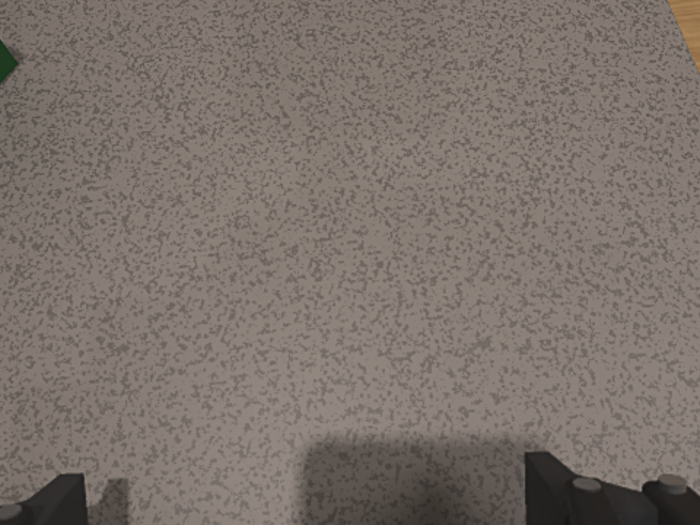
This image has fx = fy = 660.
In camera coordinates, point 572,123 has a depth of 19.9 cm.
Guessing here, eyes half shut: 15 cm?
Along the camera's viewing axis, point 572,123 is 19.9 cm out.
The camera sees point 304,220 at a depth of 18.7 cm.
